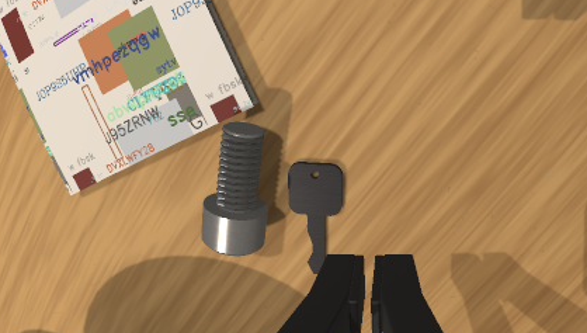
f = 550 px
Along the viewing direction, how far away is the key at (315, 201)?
Around 26.5 cm

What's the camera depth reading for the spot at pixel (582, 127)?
Around 23.1 cm

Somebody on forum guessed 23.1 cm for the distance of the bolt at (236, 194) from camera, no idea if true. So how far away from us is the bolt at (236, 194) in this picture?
Around 24.9 cm

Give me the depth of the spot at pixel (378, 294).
Around 13 cm

